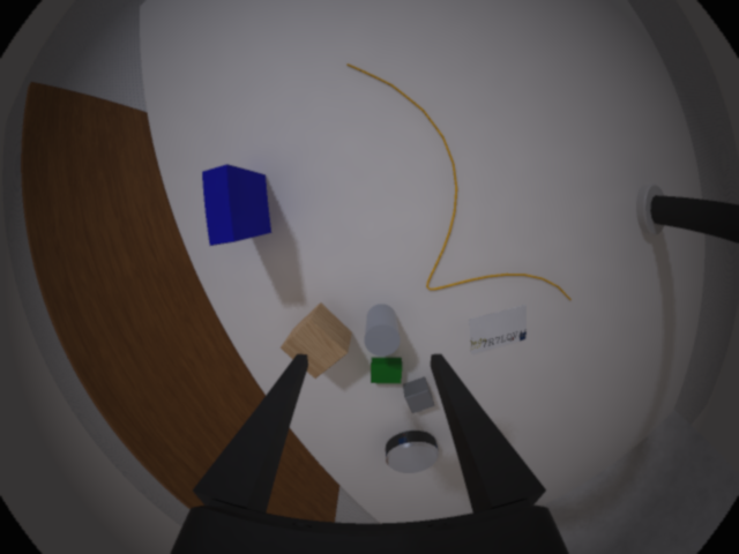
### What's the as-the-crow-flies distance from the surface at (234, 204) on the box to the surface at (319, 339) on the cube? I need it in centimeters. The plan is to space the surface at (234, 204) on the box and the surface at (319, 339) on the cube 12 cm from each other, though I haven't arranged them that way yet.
approx. 16 cm

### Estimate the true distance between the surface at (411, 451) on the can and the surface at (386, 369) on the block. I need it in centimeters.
approx. 15.4 cm

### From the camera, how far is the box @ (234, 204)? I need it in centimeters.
approx. 21.5 cm

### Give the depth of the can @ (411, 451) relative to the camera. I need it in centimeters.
approx. 33.9 cm

